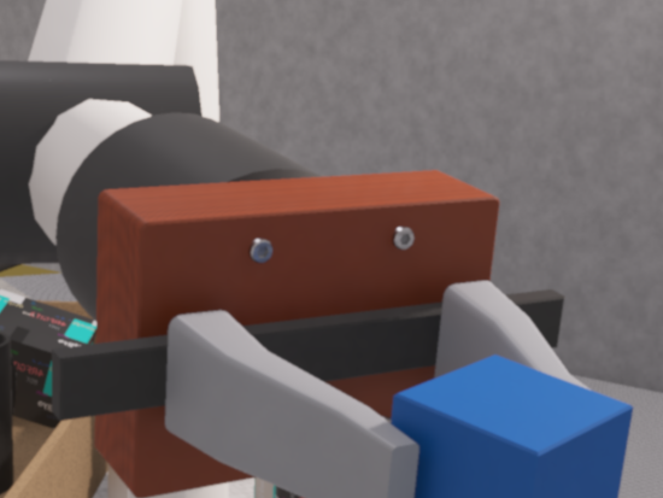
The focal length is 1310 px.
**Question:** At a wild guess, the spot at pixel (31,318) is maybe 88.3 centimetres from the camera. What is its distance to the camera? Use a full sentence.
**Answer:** The distance from the camera to the spot at pixel (31,318) is 105 centimetres.

